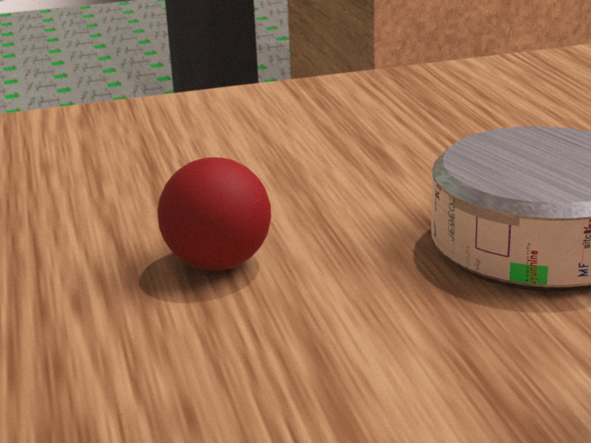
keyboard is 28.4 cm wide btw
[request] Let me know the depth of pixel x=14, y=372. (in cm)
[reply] 33.9 cm
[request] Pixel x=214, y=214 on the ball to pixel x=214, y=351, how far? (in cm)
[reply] 5.3 cm
